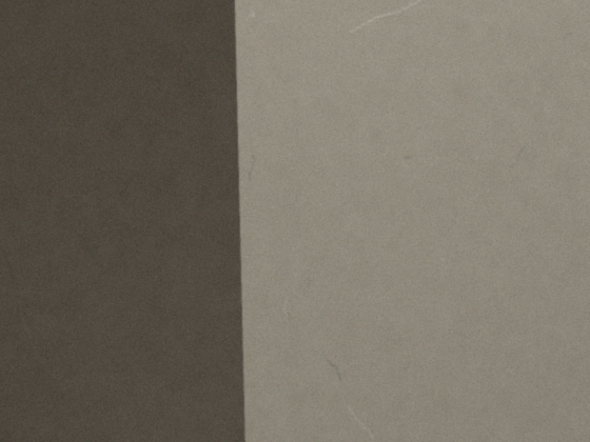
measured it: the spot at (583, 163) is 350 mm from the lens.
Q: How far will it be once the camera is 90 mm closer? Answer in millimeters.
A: 260 mm
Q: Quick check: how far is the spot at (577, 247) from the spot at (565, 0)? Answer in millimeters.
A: 46 mm
